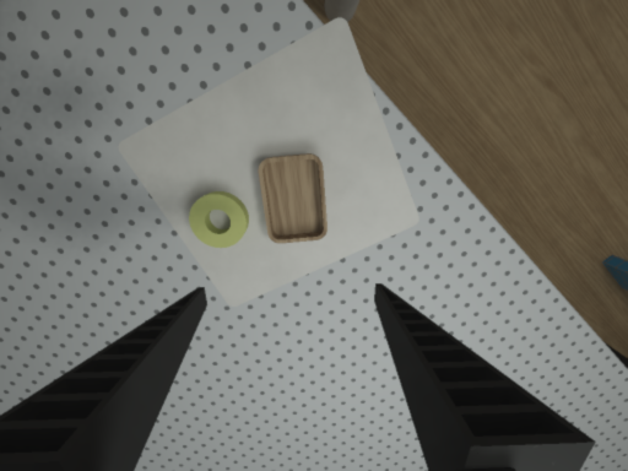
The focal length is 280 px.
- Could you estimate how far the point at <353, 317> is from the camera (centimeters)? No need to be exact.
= 42
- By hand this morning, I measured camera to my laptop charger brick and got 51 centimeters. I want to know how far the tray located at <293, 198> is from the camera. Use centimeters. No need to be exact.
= 35
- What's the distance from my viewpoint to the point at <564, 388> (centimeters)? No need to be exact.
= 49
